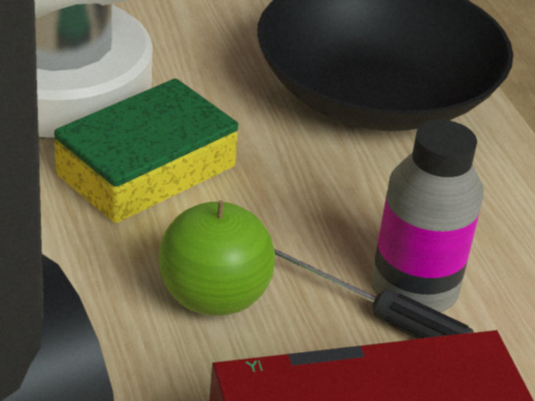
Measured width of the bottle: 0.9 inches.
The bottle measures 0.9 inches across.
